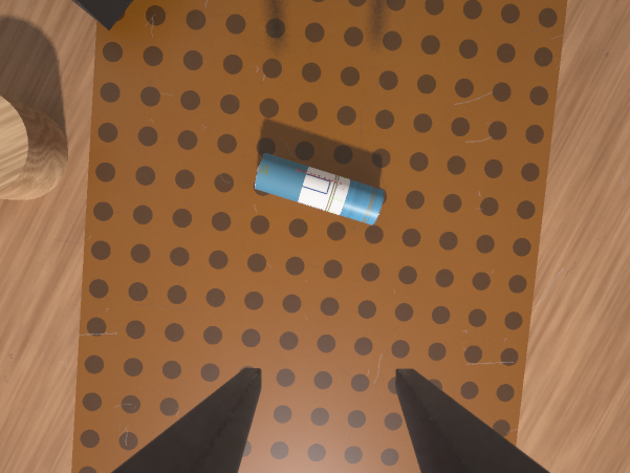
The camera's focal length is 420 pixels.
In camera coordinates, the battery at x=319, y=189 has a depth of 22.5 cm.
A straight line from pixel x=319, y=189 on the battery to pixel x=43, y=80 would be 16.9 cm long.
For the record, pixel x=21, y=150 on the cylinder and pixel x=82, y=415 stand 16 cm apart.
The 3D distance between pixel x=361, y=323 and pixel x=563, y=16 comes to 22.5 cm.
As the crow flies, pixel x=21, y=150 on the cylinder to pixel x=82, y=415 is 16 cm.
